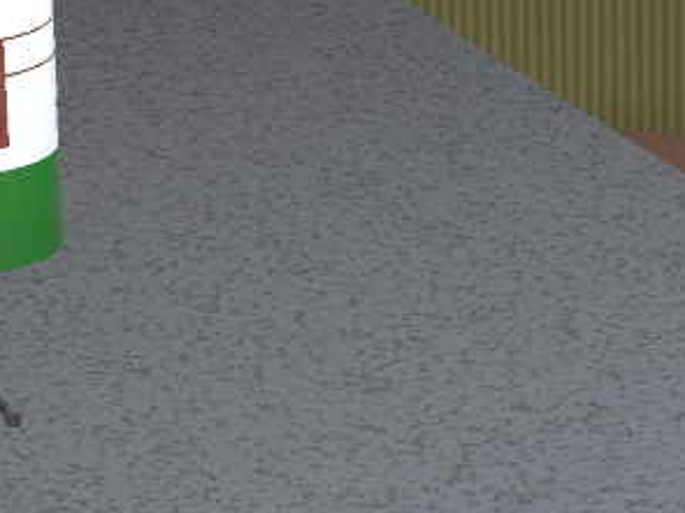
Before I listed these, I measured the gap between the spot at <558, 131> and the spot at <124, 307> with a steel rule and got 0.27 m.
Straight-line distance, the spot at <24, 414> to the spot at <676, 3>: 3.28 m.
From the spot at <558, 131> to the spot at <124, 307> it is 0.27 m.
